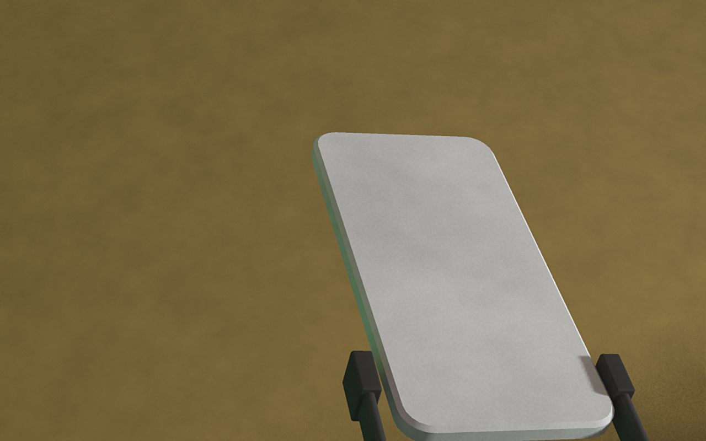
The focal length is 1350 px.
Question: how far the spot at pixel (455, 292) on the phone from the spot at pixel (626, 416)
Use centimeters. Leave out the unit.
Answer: 7.1

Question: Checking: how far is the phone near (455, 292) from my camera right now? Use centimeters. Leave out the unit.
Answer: 45.9

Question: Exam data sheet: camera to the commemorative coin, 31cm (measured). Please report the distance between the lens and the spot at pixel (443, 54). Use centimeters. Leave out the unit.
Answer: 202

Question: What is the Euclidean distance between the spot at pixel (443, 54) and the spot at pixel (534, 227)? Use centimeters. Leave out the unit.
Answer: 34.6

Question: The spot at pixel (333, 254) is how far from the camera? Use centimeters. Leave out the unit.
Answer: 179.5

